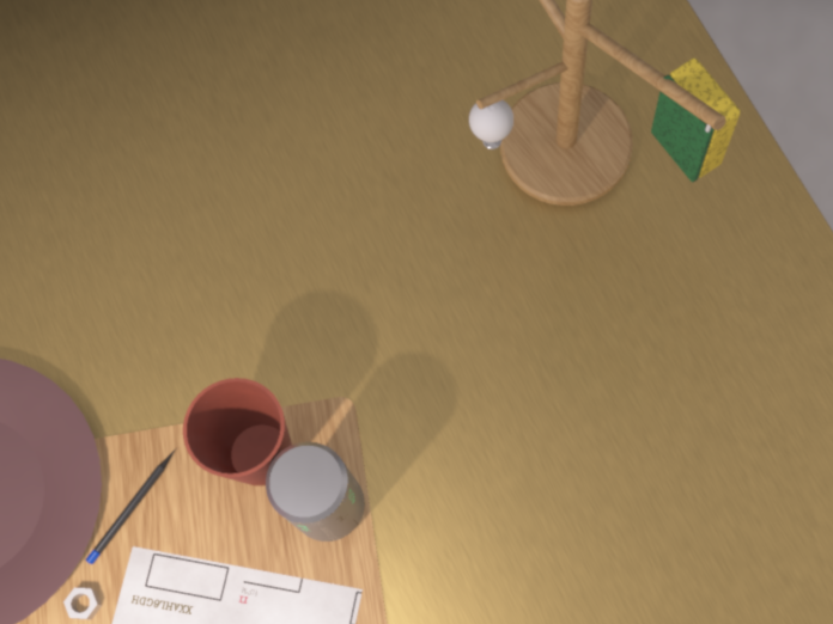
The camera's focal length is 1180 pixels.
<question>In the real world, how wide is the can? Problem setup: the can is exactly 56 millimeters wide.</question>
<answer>56 millimeters</answer>
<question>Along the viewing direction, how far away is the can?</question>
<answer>~849 millimeters</answer>
